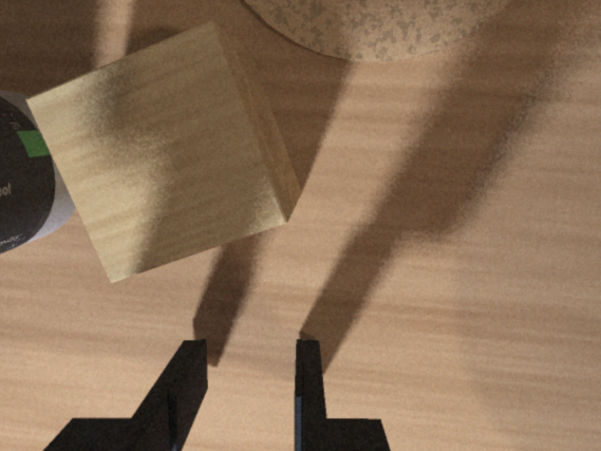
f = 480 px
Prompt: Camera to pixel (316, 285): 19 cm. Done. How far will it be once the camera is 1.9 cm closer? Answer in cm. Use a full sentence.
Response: It works out to 17.1 cm.

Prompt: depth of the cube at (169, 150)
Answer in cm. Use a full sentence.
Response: The range from the camera to the cube at (169, 150) is 12.7 cm.

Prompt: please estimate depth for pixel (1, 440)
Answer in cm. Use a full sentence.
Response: In camera coordinates, pixel (1, 440) has a depth of 21.8 cm.

